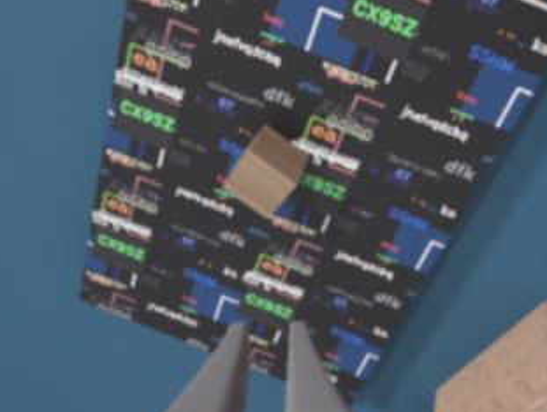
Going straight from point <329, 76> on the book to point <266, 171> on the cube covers 3.9 cm.
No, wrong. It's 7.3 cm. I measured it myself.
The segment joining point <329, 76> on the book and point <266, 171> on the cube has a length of 7.3 cm.
